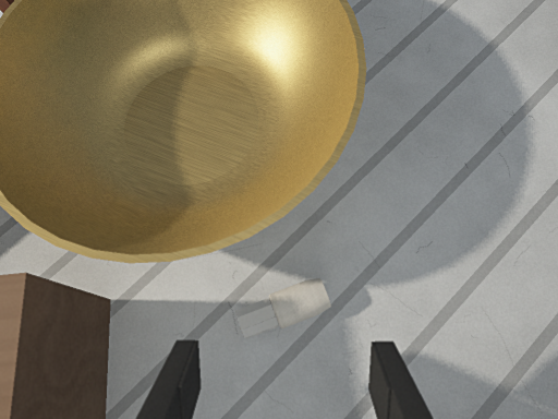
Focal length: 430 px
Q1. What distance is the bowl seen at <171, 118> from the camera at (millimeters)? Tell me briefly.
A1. Maybe 214 millimetres.

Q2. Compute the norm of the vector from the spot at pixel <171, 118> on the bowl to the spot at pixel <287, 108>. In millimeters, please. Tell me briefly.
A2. 58 millimetres or so.

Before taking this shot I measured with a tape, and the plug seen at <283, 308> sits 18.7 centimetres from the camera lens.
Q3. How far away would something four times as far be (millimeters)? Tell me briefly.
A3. That comes to 748 millimetres.

